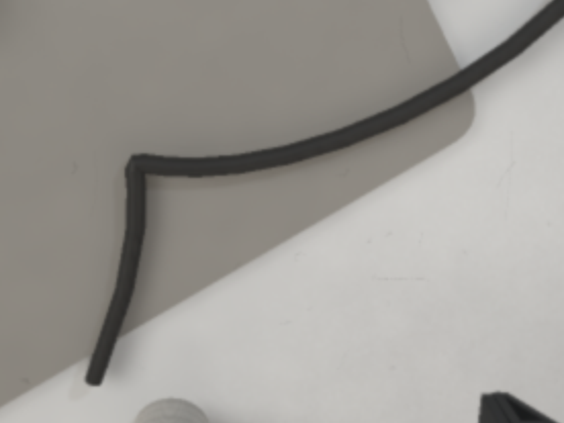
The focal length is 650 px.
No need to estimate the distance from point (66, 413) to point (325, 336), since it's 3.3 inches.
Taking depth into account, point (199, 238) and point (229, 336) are 1.3 inches apart.
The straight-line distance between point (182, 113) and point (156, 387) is 3.4 inches.
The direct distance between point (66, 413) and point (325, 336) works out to 3.3 inches.
